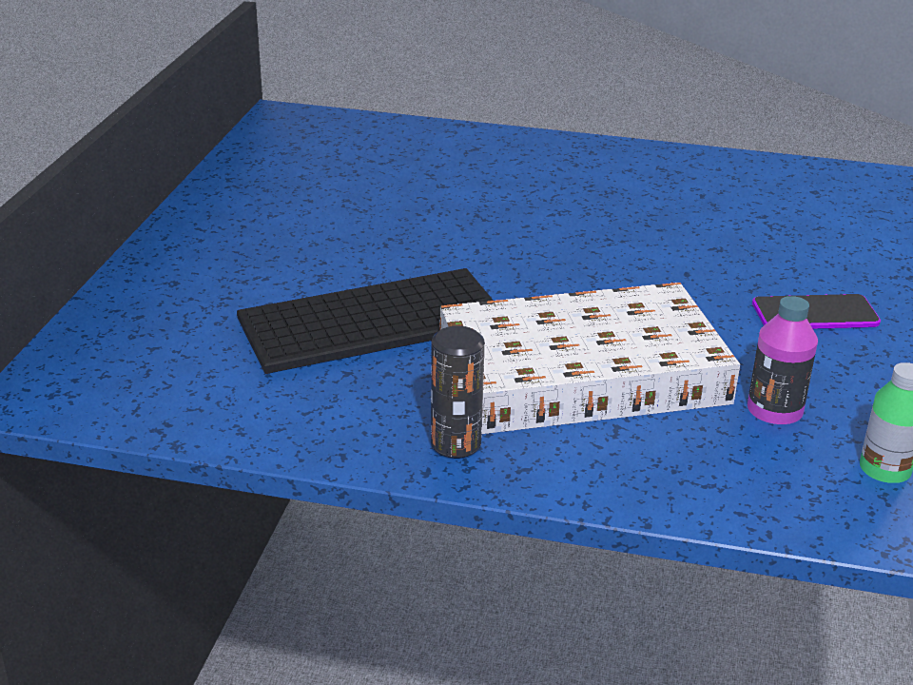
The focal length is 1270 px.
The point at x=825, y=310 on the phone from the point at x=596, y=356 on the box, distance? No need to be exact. 0.4 m
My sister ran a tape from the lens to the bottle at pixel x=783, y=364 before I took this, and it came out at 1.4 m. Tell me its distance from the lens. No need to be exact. 1.4 m
